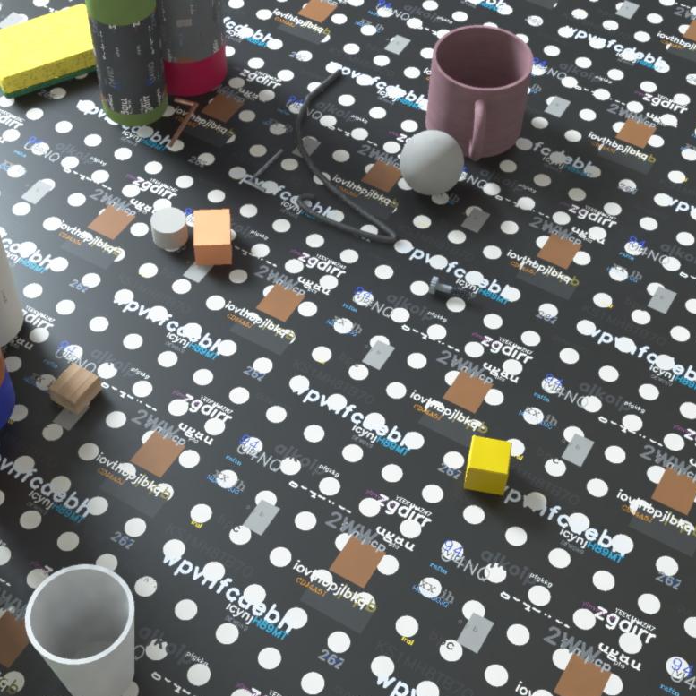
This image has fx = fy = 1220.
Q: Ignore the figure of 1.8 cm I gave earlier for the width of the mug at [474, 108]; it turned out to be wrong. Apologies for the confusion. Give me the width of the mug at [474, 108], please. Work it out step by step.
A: Depth ~ 108.8 cm
Opposite edges: (429, 83), (526, 101)
Span in the image = sqrt((526 - 429)**2 + (101 - 83)**2) = 99 px
Physical span = depth * span in the image / focal length = 108.8 * 99 / 1220 = 8.8 cm
